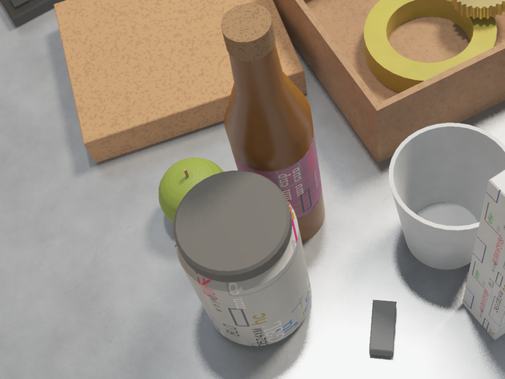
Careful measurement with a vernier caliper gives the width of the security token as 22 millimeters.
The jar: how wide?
about 79 millimeters
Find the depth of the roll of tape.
about 670 millimeters
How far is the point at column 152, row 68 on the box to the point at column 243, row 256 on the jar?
about 281 millimeters
